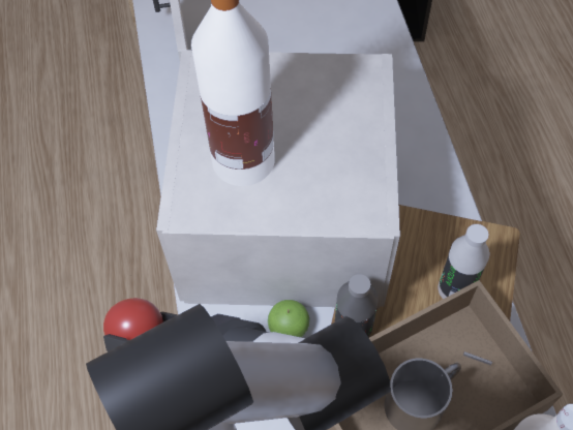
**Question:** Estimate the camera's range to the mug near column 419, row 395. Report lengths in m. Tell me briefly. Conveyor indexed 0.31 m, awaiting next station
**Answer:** Estimated at 1.126 meters.

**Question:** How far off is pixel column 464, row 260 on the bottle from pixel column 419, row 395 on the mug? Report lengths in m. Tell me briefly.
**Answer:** 0.211 meters or so.

